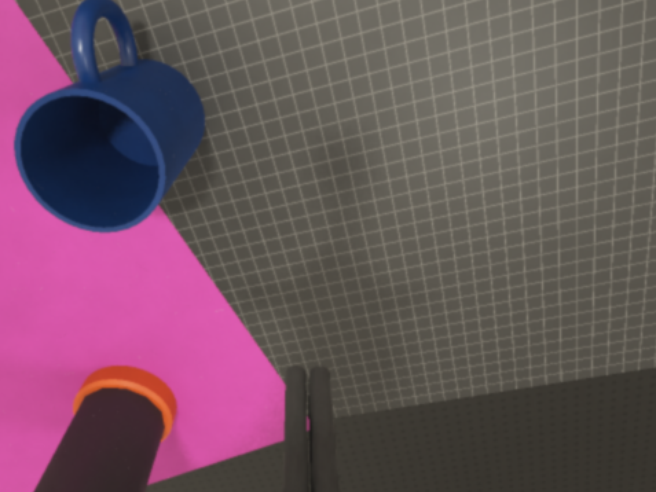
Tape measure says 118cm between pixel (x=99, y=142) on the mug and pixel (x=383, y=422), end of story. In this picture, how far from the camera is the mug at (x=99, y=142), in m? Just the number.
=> 0.219
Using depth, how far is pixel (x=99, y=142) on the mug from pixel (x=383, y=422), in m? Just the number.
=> 1.18
